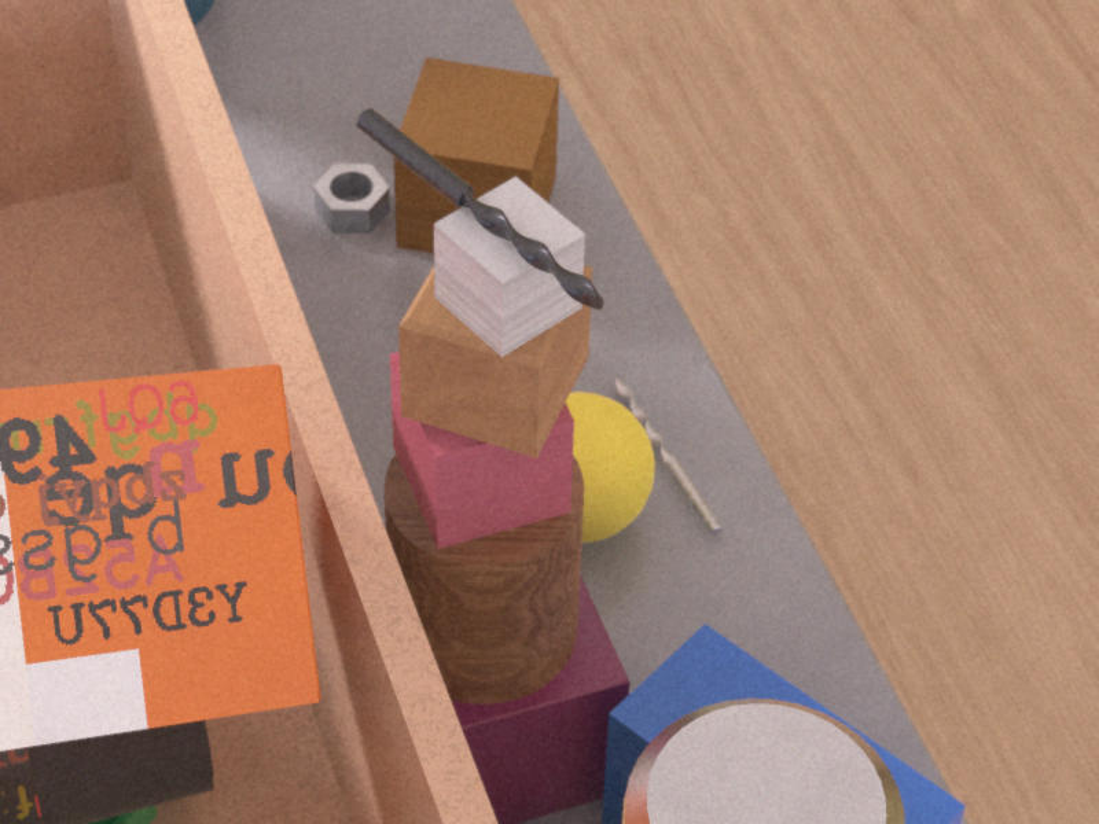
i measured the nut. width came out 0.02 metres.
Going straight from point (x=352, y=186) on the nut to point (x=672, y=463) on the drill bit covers 0.13 metres.
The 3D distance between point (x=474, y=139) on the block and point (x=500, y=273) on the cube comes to 0.22 metres.
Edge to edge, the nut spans 0.02 metres.
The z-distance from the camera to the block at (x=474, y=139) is 0.69 metres.
